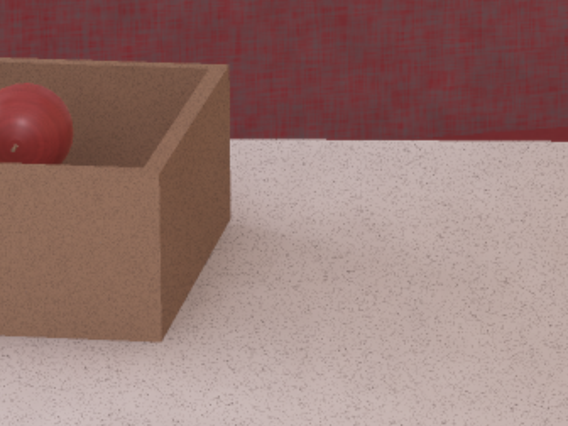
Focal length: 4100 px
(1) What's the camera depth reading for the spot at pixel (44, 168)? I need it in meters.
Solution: 2.79 m.
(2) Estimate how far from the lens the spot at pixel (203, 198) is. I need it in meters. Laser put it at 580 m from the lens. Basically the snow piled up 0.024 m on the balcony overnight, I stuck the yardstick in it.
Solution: 580 m can't be right. It looks like about 2.97 m.
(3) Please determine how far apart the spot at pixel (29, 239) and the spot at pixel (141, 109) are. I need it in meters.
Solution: 0.29 m.
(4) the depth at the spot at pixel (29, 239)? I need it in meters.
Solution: 2.8 m.
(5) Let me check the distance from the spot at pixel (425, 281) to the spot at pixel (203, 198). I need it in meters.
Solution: 0.17 m.
